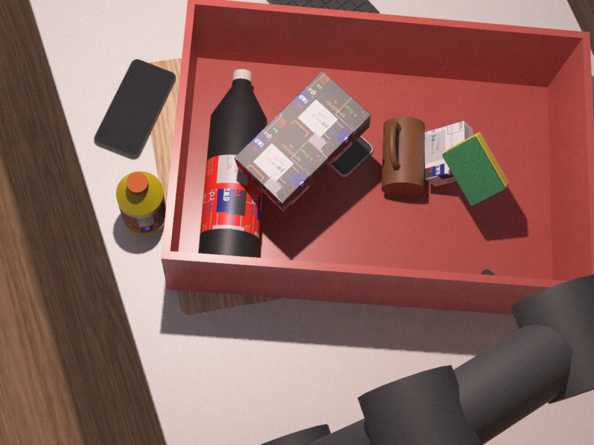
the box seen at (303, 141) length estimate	0.18 m.
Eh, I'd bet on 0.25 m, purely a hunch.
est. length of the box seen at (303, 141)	0.18 m.
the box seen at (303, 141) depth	1.4 m.
